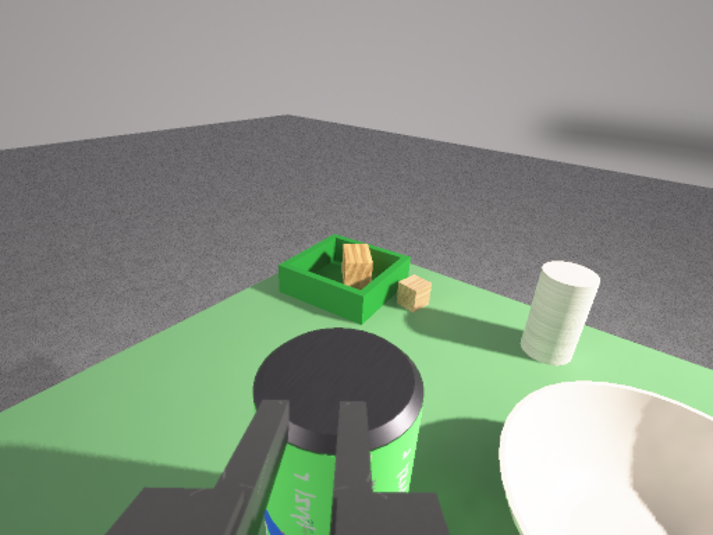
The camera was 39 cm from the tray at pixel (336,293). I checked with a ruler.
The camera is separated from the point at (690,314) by 171.9 cm.
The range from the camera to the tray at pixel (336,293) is 39 cm.
